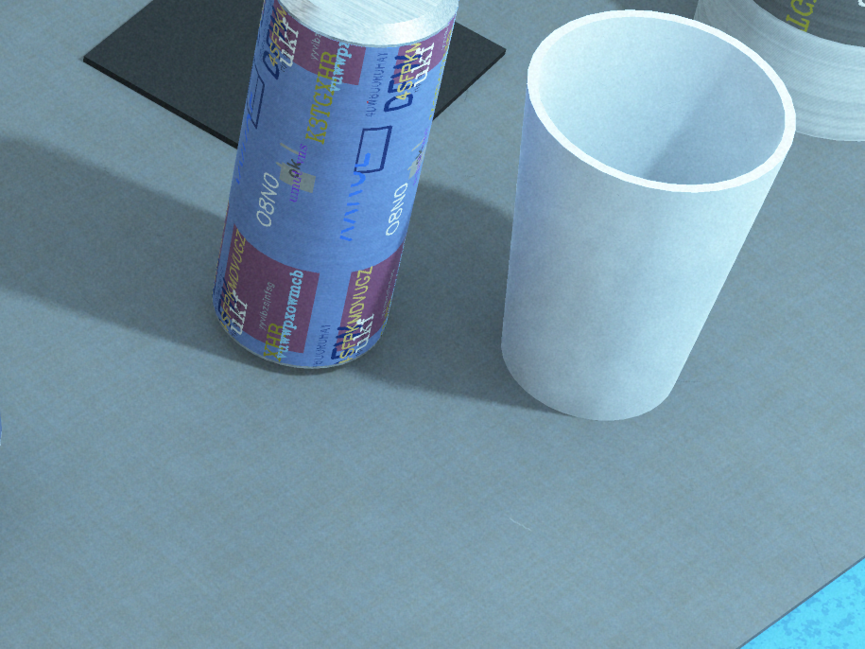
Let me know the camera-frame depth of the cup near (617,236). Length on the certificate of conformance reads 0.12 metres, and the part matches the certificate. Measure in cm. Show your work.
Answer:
Actual size ≈ 12.0 cm (from the question)
Opposite edges: (522, 387), (699, 23)
Apparent size = √((699 − 522)² + (387 − 23)²) = 405 px
Focal length ≈ 3630 px
Depth = focal length × actual size ÷ apparent size = 3630 × 12.0 ÷ 405 = 107.6 cm
